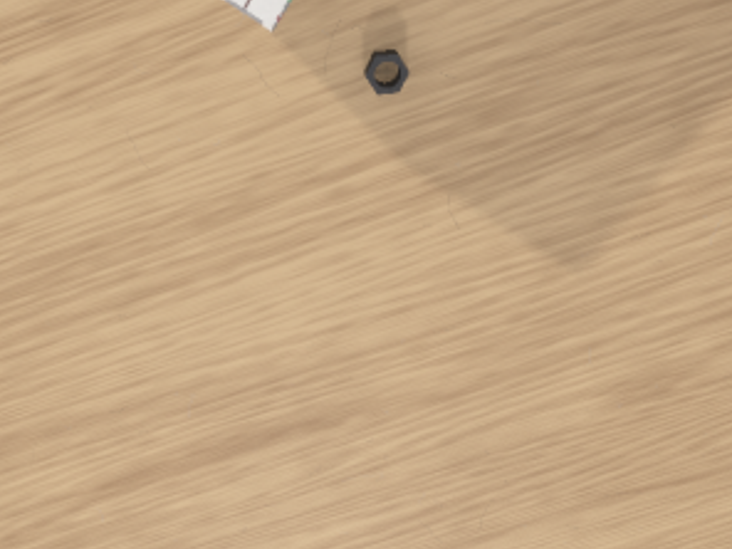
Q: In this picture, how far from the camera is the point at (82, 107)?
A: Roughly 26.9 cm.
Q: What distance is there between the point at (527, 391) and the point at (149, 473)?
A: Roughly 11.9 cm.
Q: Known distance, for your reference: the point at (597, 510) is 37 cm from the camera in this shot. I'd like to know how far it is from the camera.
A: 37 cm.
